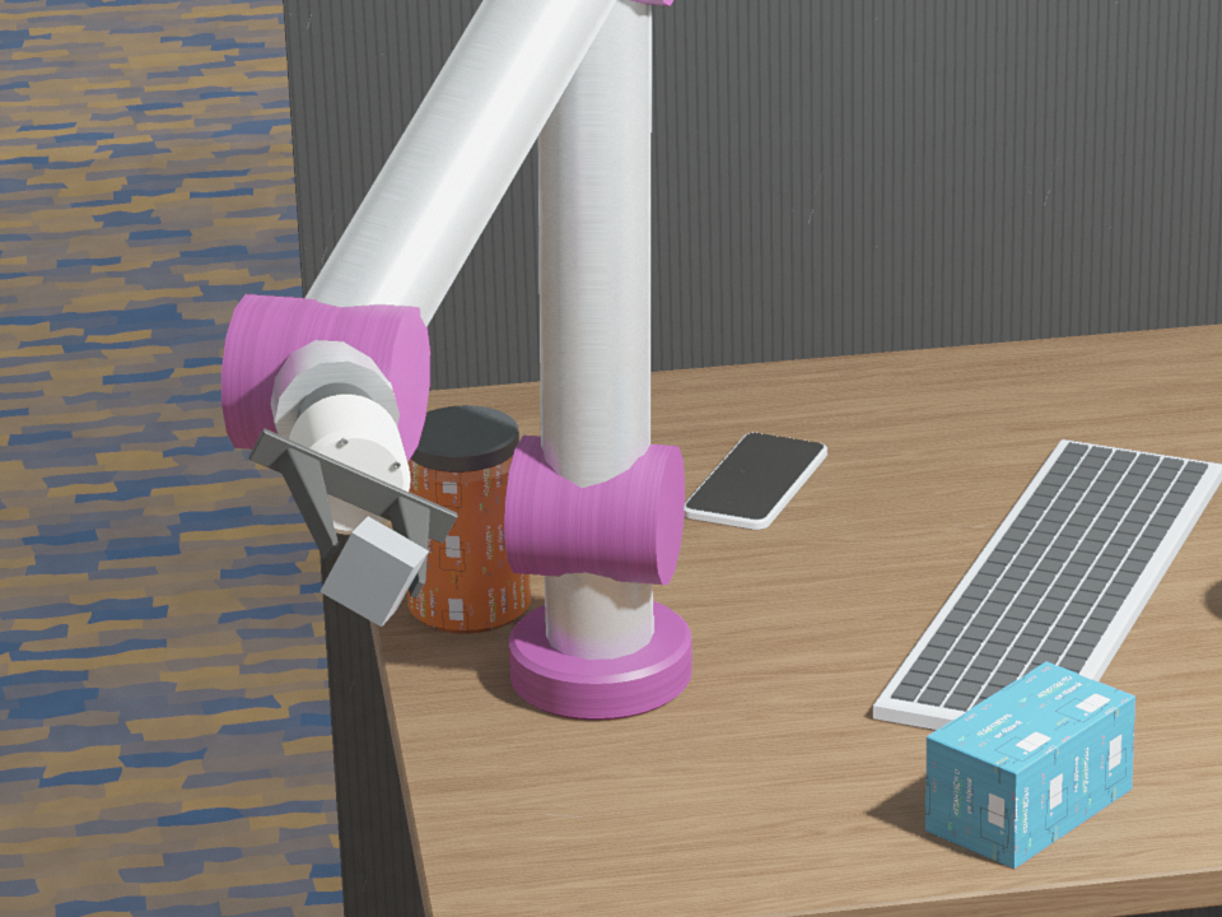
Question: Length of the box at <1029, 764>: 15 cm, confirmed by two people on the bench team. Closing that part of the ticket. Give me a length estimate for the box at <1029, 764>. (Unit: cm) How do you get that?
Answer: Actual size = 15.0 cm (your figure)
So the length is 15.0 cm.
